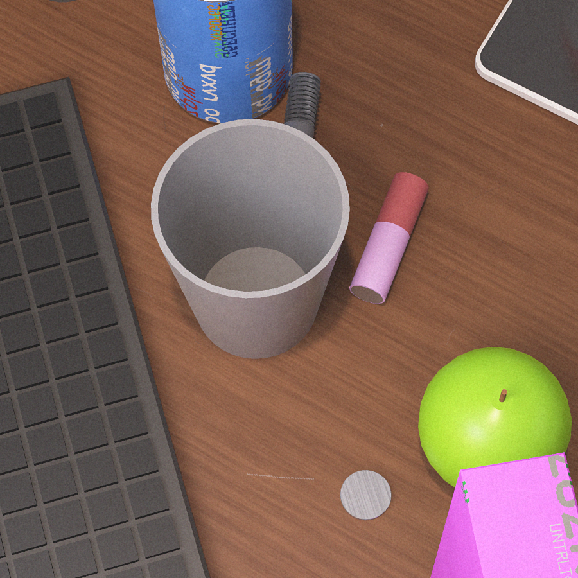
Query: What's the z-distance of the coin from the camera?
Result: Estimated at 31.9 inches.
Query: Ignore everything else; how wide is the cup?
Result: It measures about 3.3 inches.
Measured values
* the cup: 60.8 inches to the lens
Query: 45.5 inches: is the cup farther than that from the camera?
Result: yes
